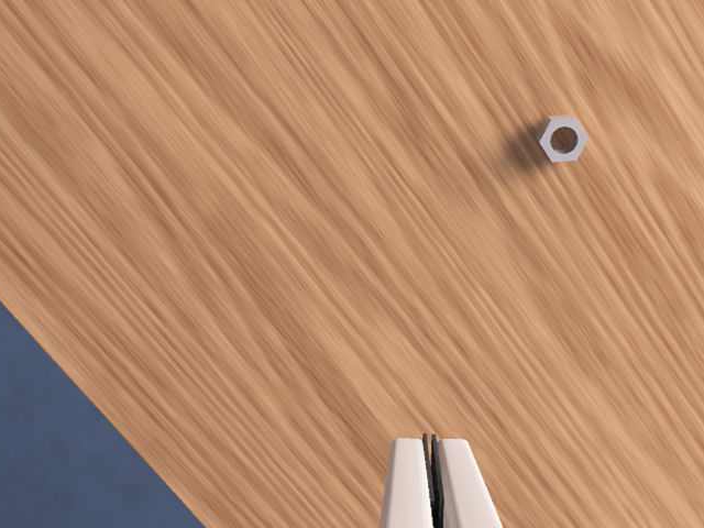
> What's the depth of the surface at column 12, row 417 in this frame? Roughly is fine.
132 centimetres
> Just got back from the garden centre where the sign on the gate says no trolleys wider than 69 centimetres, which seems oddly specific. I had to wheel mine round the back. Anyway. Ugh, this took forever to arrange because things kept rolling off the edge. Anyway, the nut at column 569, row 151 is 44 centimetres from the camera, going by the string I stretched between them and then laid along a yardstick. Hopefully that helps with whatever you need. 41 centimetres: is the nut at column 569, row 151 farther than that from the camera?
Yes
